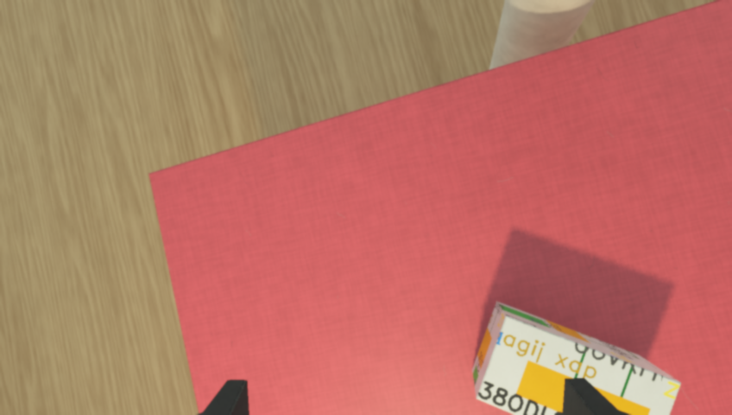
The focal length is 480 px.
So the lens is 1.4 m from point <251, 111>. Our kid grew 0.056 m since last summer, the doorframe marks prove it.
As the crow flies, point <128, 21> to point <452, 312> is 1.449 m.
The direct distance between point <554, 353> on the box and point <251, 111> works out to 1.175 m.
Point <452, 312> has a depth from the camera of 0.524 m.
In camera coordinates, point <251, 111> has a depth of 1.4 m.
